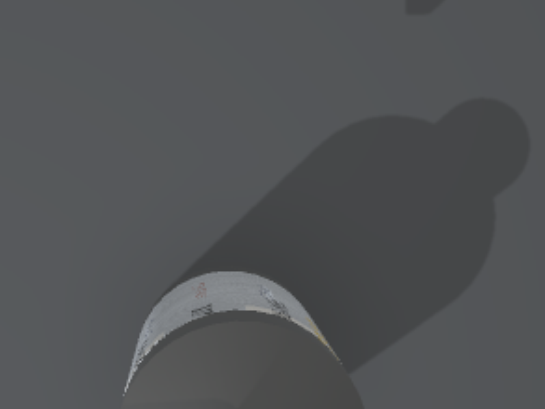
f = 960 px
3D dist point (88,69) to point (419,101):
4.9 inches.
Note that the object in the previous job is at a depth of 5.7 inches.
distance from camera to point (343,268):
14.8 inches.
